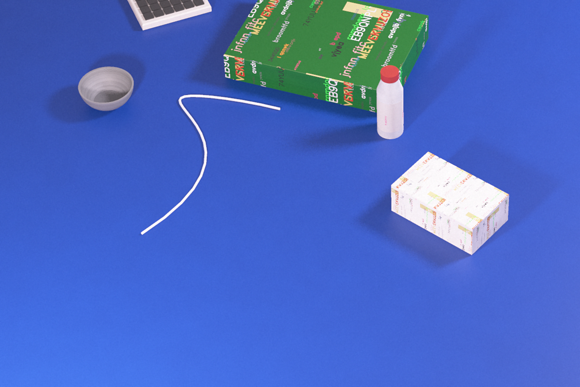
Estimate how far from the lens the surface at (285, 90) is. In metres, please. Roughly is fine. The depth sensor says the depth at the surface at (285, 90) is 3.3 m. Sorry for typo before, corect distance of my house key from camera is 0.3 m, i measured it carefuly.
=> 3.3 m
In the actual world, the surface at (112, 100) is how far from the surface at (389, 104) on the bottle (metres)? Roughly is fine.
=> about 0.5 m
